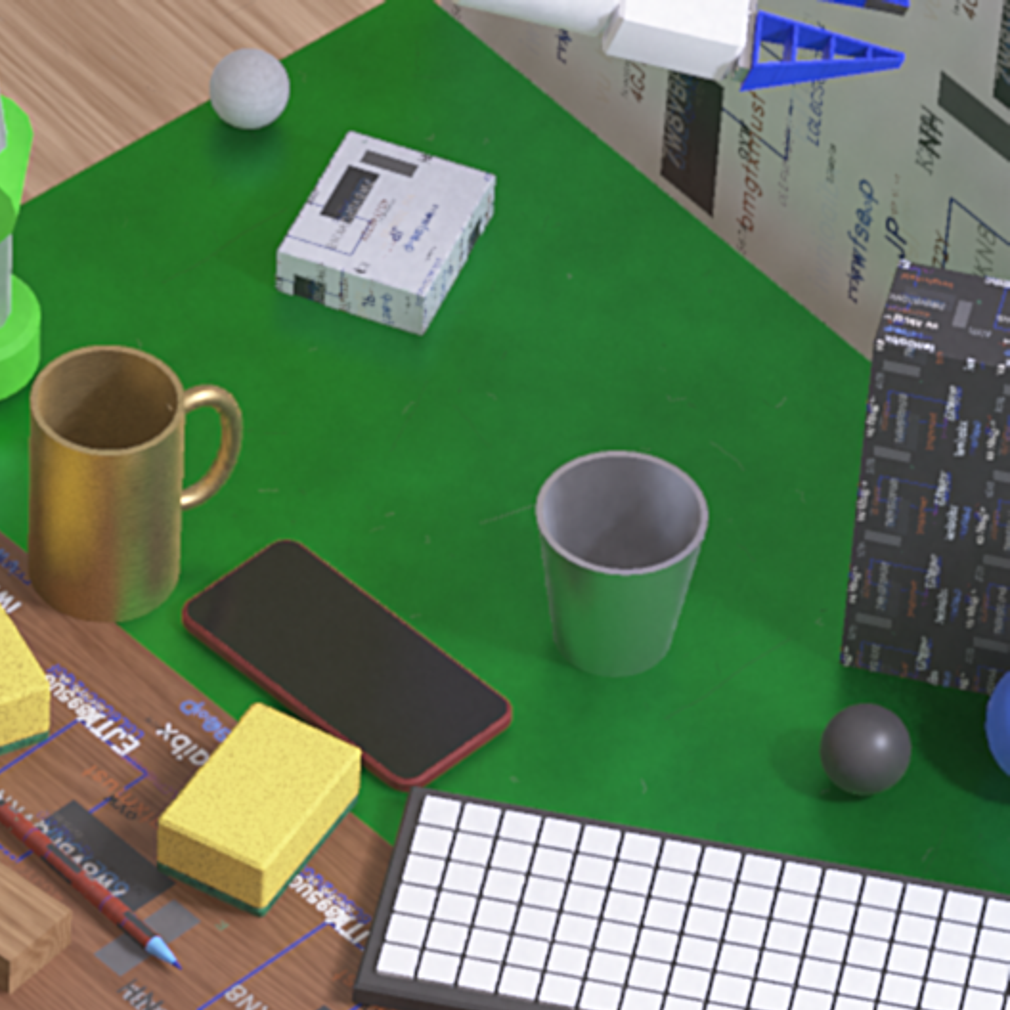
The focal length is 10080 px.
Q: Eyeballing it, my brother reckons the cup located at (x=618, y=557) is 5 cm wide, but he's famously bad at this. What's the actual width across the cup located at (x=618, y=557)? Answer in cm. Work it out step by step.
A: Distance from the camera ≈ 474.3 cm
Endpoints: (539, 539), (687, 585)
Size in the image = √((687 − 539)² + (585 − 539)²) = 155 px
Physical size = distance from the camera × size in the image ÷ focal length = 474.3 × 155 ÷ 10080 = 7.3 cm
